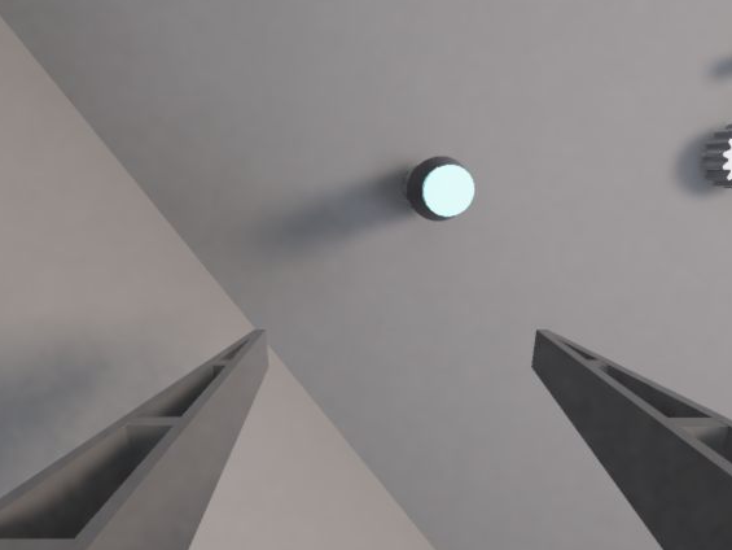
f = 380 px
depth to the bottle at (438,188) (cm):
23
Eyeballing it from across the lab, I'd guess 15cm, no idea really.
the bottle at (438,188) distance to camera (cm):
23
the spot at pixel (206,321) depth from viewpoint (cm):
34
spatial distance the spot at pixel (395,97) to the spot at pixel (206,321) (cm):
26
